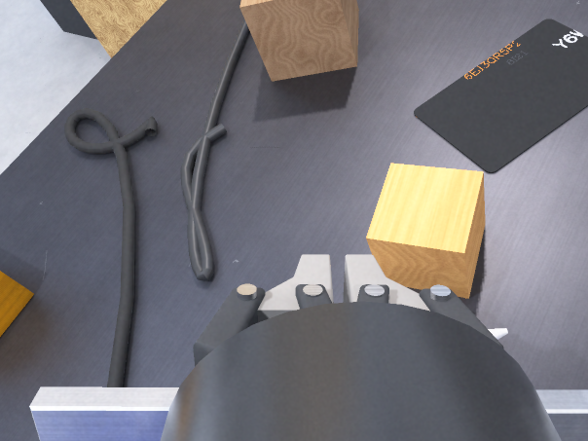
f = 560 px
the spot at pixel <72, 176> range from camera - 32 cm
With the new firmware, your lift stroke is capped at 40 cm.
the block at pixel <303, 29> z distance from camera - 28 cm
